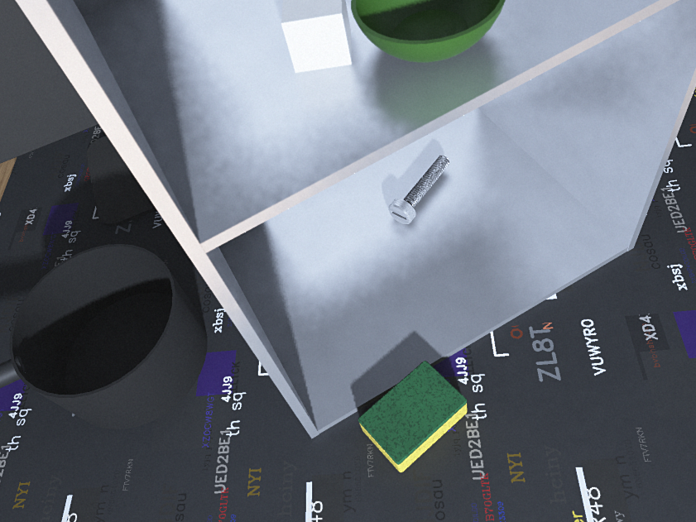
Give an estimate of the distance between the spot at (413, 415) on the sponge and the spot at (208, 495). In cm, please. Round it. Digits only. 21
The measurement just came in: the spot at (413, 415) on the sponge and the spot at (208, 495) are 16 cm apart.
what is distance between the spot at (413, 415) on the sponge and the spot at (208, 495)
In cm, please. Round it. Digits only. 16
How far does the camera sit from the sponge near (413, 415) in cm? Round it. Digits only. 43
